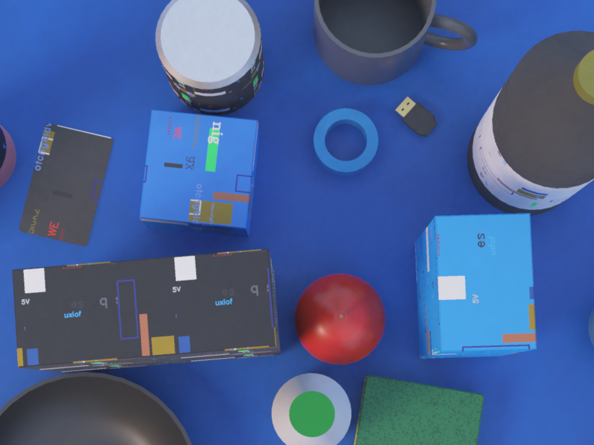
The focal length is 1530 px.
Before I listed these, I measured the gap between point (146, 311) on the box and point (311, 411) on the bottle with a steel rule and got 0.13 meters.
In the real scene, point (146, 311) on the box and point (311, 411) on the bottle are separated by 0.13 meters, point to point.
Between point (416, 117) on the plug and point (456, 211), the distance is 0.08 meters.
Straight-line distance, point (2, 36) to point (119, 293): 0.32 meters.
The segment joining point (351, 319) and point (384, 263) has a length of 0.08 meters.
